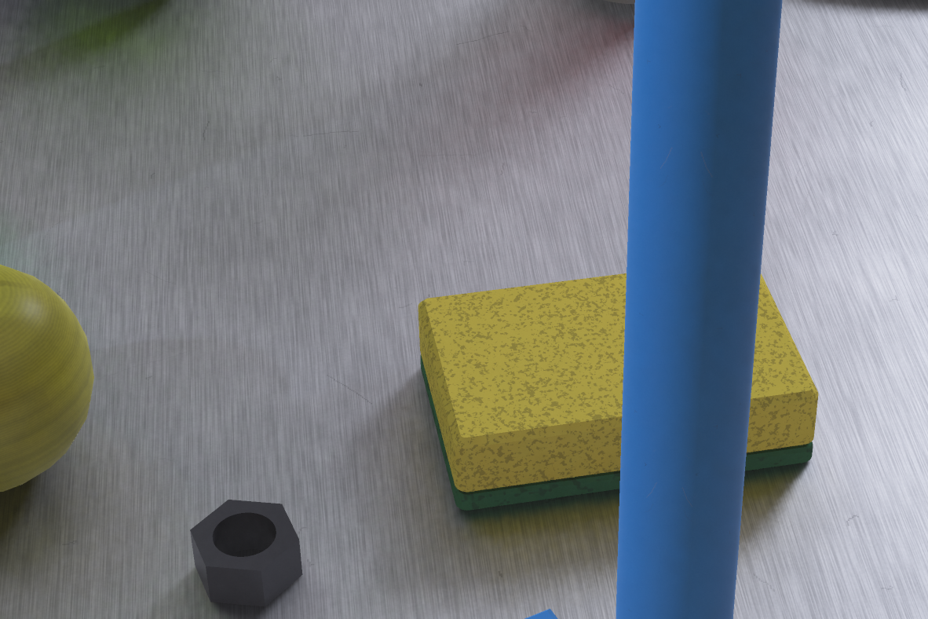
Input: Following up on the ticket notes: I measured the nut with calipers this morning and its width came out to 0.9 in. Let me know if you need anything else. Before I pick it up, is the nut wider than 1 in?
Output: No.
